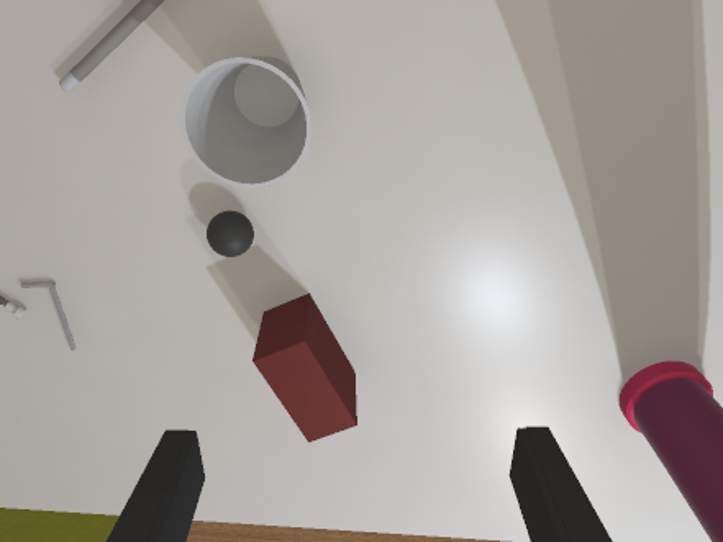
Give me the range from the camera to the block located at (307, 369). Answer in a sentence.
It's about 458 mm away.
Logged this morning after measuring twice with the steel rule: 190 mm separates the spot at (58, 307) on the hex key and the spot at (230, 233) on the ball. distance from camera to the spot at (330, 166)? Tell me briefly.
Depth: 426 mm.
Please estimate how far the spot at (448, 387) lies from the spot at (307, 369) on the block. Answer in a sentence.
I get 174 mm.
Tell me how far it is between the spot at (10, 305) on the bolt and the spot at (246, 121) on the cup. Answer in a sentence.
I get 274 mm.
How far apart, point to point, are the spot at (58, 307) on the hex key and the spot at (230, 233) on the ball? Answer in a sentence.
No need to estimate: it's 190 mm.
